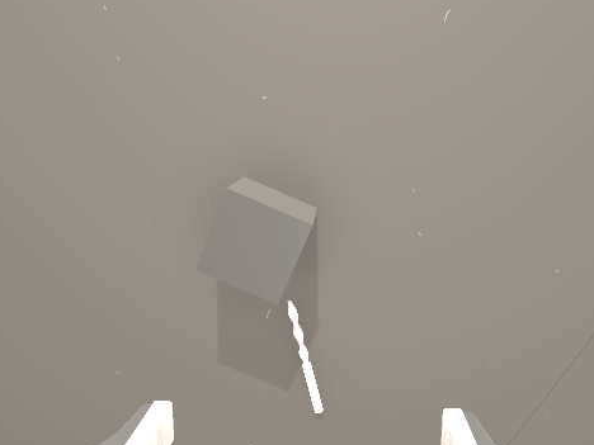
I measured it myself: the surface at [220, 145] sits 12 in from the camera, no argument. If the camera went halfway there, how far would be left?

6 in

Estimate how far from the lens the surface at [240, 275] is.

10.6 in

